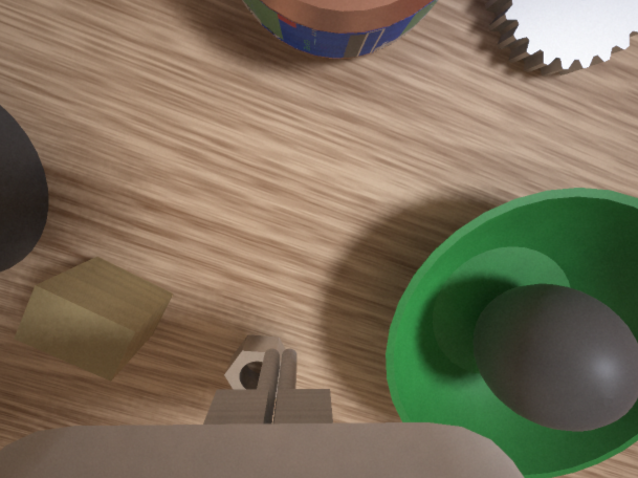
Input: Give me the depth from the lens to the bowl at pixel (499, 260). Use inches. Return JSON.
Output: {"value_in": 5.7}
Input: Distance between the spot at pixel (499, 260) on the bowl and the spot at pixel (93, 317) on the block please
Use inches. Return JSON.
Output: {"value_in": 6.4}
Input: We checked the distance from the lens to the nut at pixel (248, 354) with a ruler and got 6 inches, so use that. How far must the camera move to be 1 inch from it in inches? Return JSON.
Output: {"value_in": 5}
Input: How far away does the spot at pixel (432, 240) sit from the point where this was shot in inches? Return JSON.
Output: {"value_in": 6.1}
